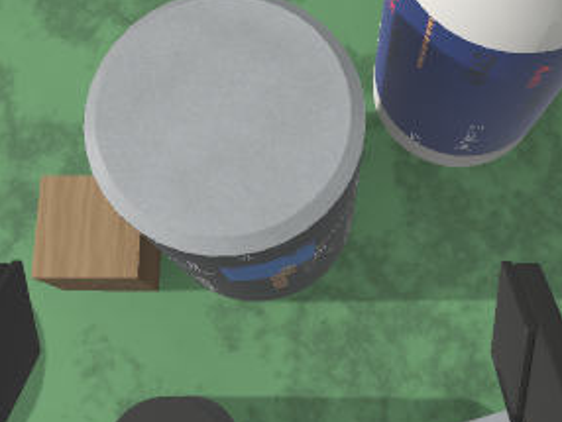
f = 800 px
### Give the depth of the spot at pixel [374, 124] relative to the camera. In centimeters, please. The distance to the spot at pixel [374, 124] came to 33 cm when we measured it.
33 cm

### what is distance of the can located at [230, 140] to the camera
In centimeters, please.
21.2 cm

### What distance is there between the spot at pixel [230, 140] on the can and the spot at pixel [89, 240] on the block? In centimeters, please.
9.8 cm

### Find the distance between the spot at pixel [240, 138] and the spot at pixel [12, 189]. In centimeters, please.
15.6 cm

